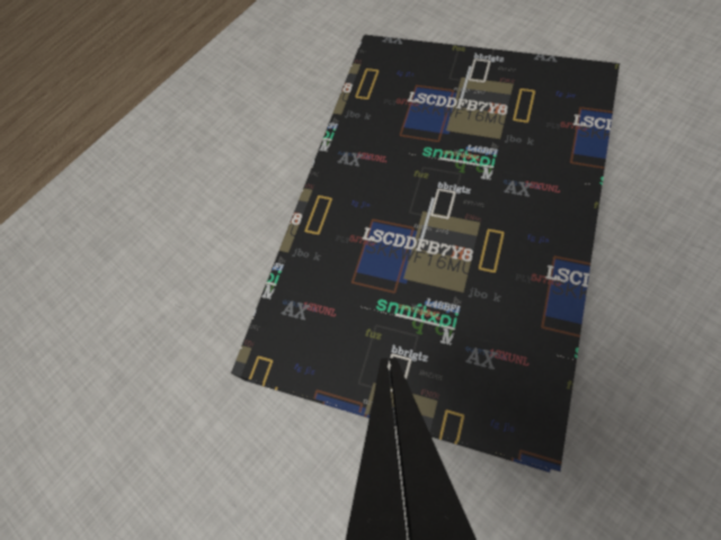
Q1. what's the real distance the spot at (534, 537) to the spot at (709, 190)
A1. Roughly 19.4 centimeters.

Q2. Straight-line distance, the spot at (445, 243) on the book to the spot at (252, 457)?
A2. Roughly 13.8 centimeters.

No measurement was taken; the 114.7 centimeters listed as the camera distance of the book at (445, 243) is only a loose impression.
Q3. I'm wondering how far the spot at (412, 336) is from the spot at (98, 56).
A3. Roughly 181.2 centimeters.

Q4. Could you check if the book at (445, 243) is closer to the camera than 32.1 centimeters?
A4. Yes.

